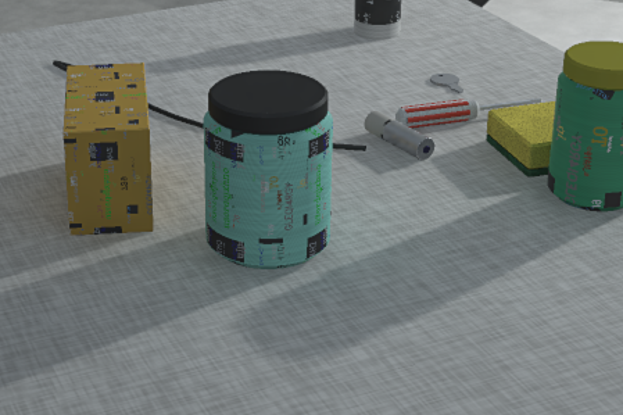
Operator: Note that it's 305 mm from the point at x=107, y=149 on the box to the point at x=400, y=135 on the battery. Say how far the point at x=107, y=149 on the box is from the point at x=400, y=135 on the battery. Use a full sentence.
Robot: In the real scene, the point at x=107, y=149 on the box and the point at x=400, y=135 on the battery are separated by 305 mm, point to point.
